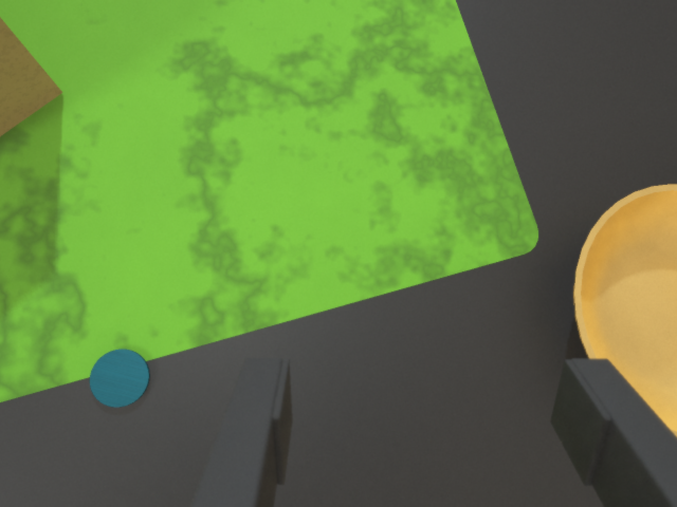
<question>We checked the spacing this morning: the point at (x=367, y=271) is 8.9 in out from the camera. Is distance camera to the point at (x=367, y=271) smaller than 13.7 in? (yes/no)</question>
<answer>Yes.</answer>
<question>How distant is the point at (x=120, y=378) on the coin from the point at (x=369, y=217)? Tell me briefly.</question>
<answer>Straight line: 5.1 in.</answer>
